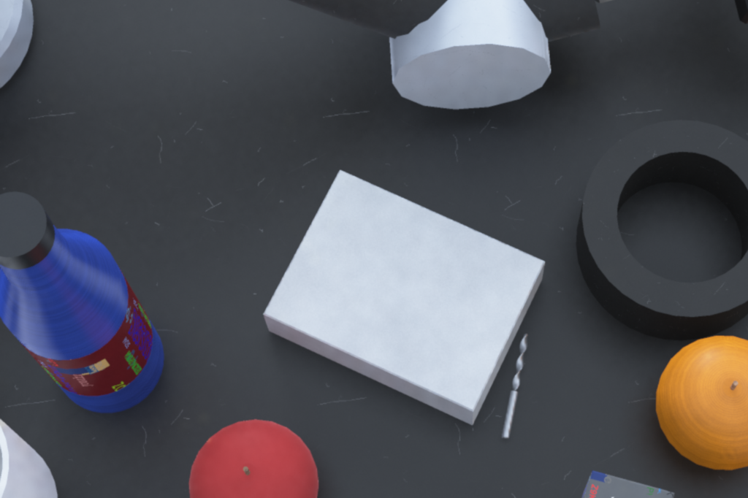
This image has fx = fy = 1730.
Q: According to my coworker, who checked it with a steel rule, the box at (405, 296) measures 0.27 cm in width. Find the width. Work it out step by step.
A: 0.27 cm can't be right, so I'll go by the picture.
Distance ~ 94.3 cm
Endpoints: (299, 246), (511, 344)
Apparent size = sqrt((511 - 299)**2 + (344 - 246)**2) = 234 px
True size = distance * apparent size / focal length = 94.3 * 234 / 1730 = 12.8 cm
